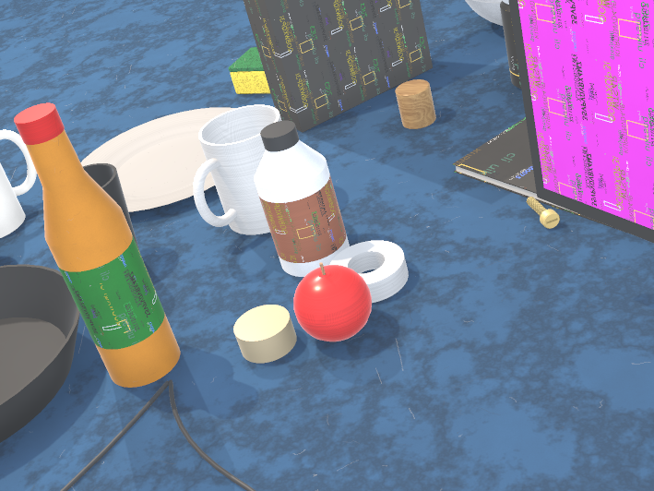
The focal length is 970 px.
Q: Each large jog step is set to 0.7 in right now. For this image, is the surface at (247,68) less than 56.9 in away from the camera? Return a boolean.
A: True
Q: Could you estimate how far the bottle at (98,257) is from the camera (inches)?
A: It's roughly 27.9 in from the lens.
